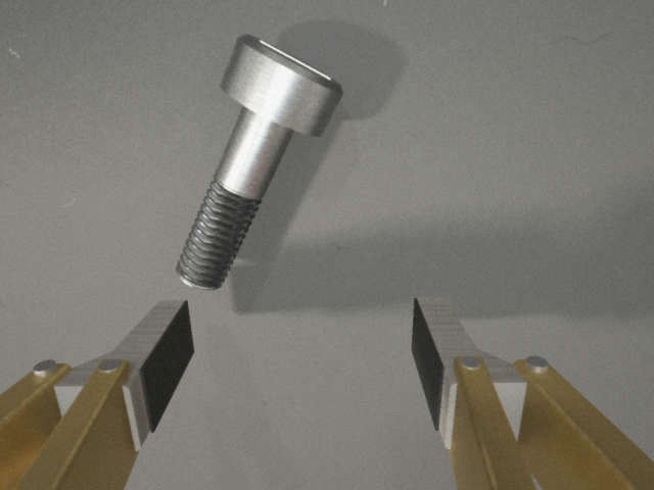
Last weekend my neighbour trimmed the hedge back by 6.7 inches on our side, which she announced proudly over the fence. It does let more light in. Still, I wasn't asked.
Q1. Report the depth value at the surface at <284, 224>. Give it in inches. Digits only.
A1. 6

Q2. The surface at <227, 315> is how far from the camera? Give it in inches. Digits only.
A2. 6.6

